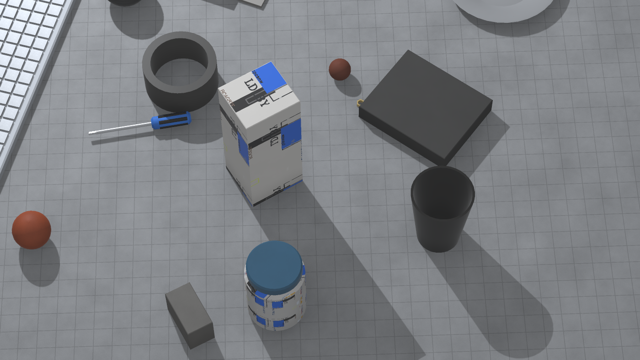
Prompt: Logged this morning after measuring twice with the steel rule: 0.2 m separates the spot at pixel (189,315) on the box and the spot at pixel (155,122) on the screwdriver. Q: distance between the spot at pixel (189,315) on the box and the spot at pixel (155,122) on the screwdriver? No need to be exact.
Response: 0.2 m

